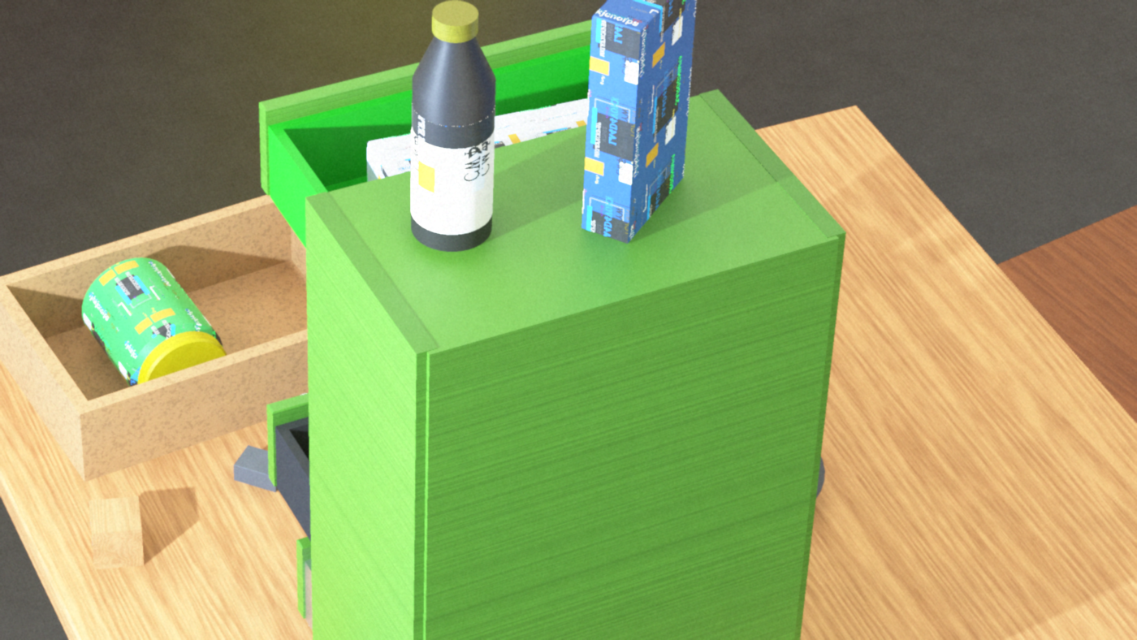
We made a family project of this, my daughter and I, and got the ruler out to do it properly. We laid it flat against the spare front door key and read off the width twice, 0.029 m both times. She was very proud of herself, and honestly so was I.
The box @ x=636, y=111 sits 2.2 m from the camera.
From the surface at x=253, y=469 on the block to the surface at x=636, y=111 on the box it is 0.7 m.
